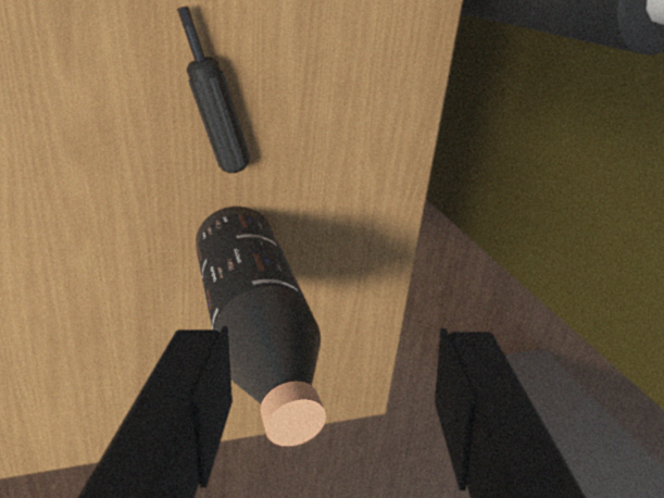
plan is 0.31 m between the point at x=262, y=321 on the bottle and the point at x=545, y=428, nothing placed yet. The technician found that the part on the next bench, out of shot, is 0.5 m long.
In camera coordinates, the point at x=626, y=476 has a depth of 1.5 m.
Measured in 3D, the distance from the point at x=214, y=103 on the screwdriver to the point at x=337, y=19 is 0.1 m.
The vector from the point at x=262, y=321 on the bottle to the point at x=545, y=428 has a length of 0.22 m.
